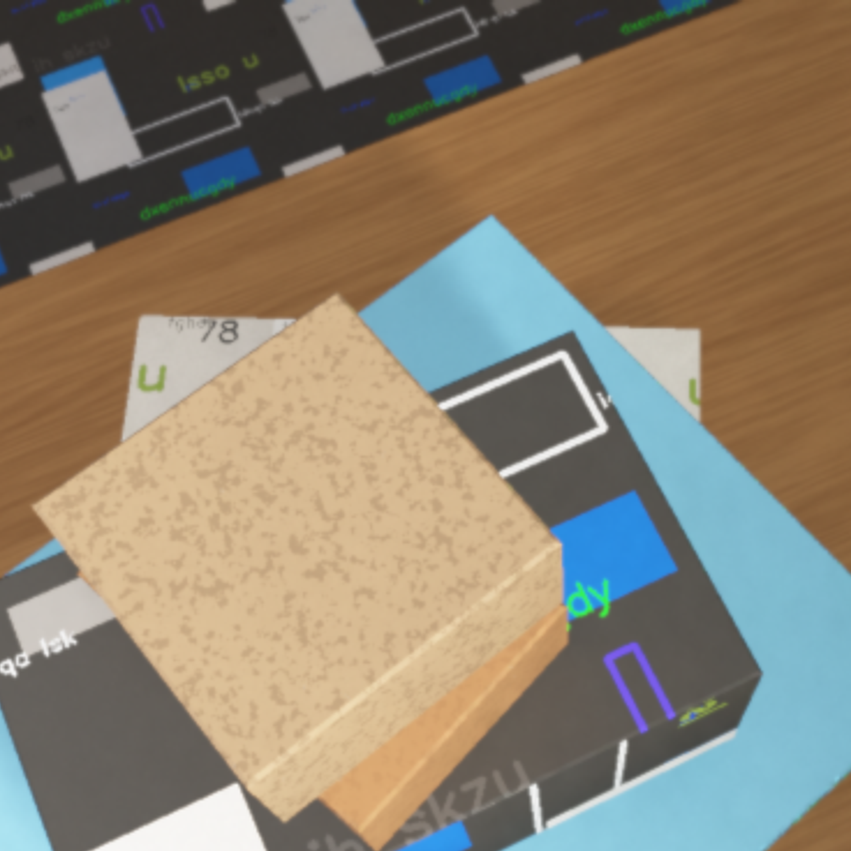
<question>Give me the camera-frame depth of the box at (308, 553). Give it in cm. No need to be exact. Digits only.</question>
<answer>23</answer>
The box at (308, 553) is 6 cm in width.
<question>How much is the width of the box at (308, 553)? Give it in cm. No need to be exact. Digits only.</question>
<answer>6</answer>
